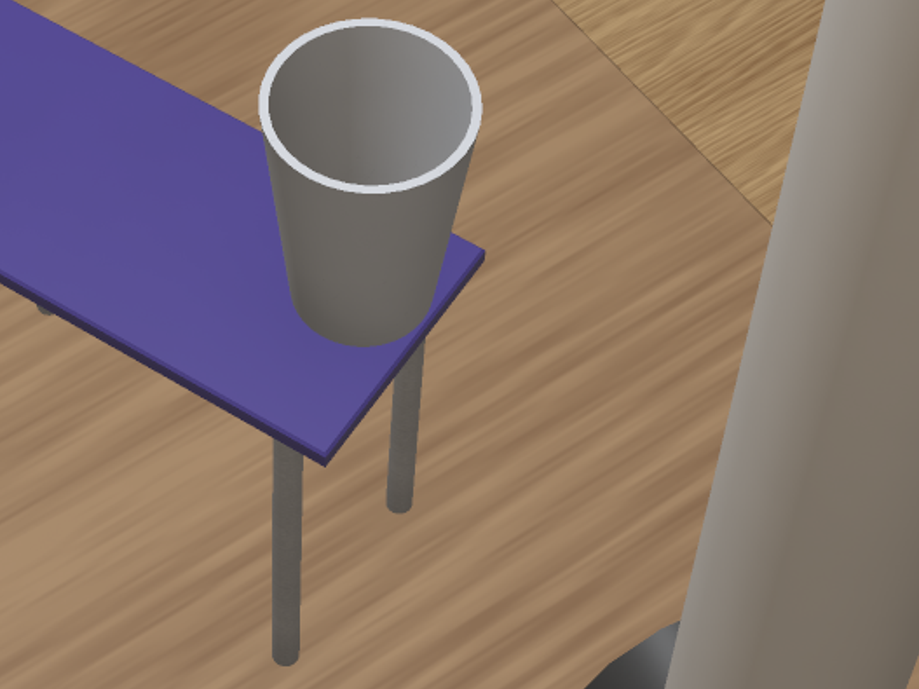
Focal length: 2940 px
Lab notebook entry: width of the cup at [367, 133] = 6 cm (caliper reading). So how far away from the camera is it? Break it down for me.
True span ≈ 6.0 cm (as stated)
Edges: (267, 155), (457, 206)
Apparent span = √((457 − 267)² + (206 − 155)²) = 197 px
Depth = focal length × true span / apparent span = 2940 × 6.0 / 197 = 89.5 cm
